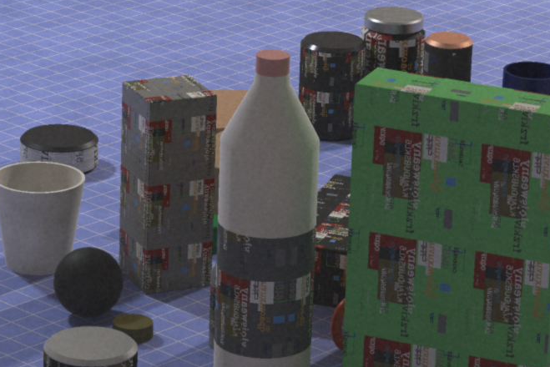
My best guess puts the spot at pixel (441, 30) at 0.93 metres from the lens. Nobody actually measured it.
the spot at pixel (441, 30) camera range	3.74 metres
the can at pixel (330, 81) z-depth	3.29 metres
